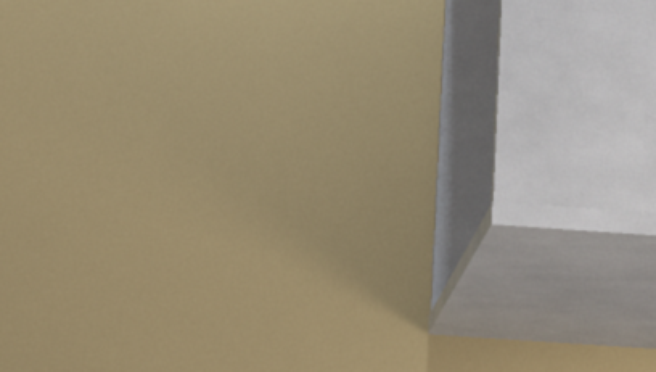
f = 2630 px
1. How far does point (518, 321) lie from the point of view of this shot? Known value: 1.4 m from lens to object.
1.4 m
